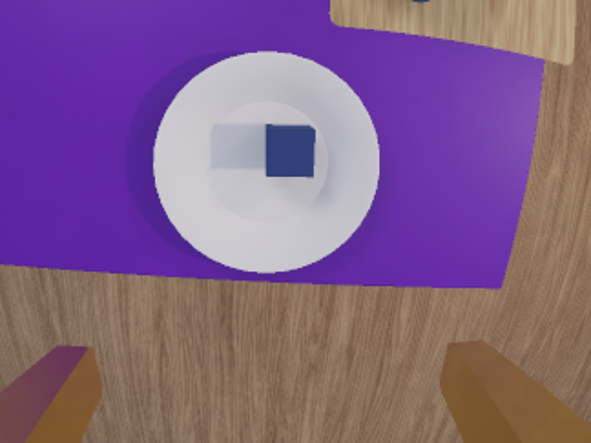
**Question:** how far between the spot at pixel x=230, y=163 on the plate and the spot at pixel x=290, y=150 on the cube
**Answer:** Around 2.4 inches.

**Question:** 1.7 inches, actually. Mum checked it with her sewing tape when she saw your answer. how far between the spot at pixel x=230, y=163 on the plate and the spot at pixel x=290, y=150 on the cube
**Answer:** Based on your figure, 1.7 inches.

